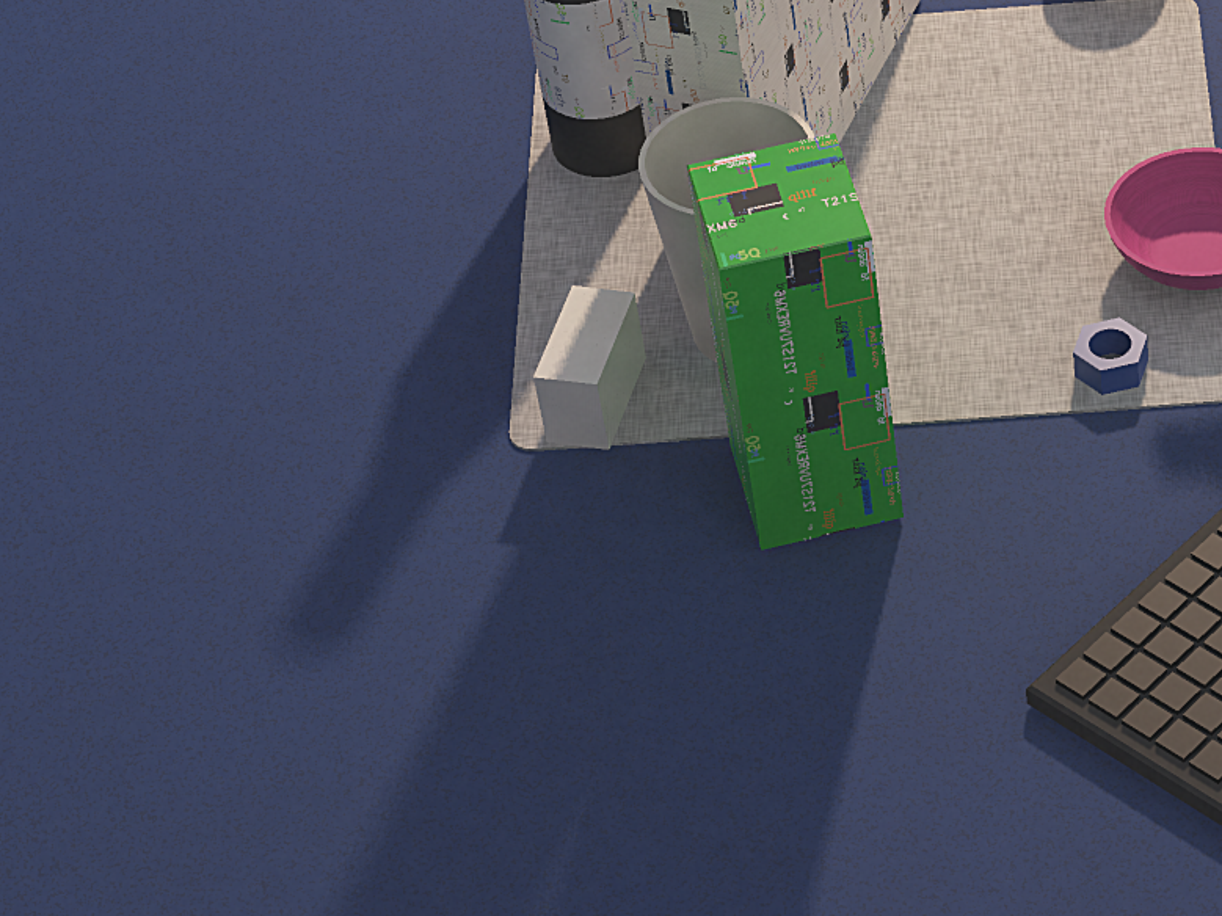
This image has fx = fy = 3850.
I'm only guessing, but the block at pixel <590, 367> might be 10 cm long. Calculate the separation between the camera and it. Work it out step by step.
Real span ≈ 7.9 cm
Opposite edges: (559, 443), (620, 290)
Span in the image = sqrt((620 - 559)^2 + (443 - 290)^2) = 165 px
Depth = focal length * real span / span in the image = 3850 * 7.9 / 165 = 184.3 cm
